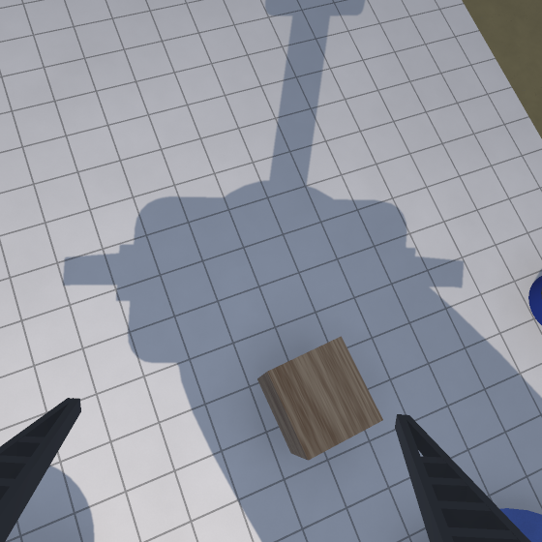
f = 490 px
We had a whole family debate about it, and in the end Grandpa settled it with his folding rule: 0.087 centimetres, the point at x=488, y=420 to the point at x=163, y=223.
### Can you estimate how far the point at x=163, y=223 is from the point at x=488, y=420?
It looks closer to 26.9 centimetres, so I'd double-check that 0.087 centimetres.

